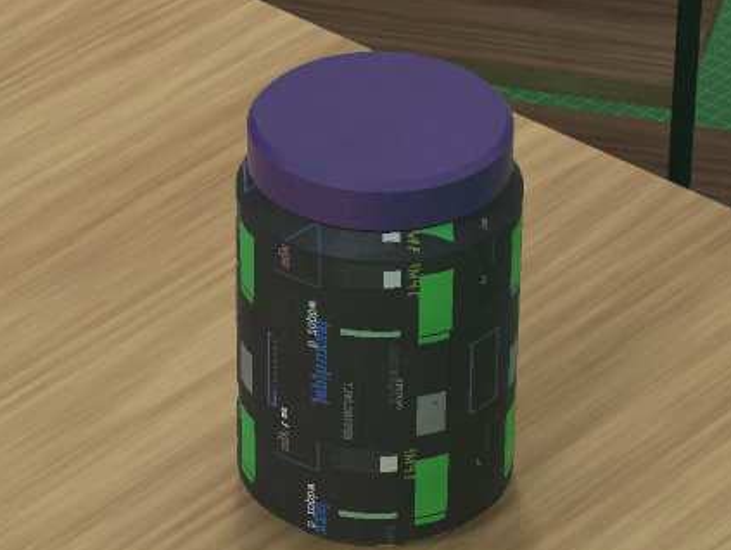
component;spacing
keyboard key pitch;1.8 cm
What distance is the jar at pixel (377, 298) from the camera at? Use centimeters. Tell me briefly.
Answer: Close to 106.7 cm.
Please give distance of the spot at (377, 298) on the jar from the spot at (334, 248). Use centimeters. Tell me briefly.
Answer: Estimated: 1.7 cm.
